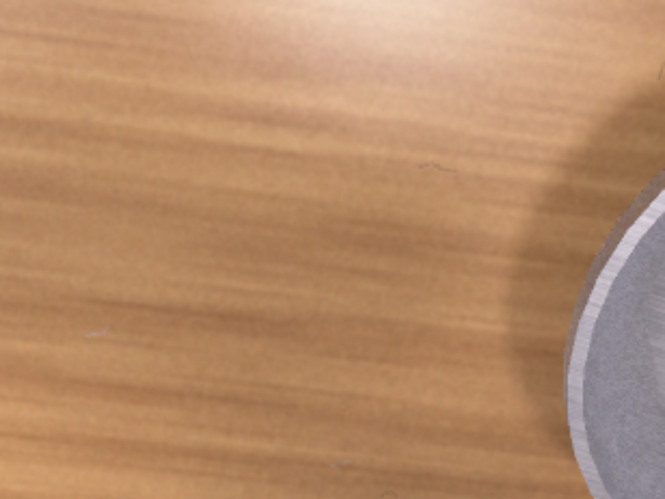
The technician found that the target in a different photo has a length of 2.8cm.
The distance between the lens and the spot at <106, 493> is 25.8cm.
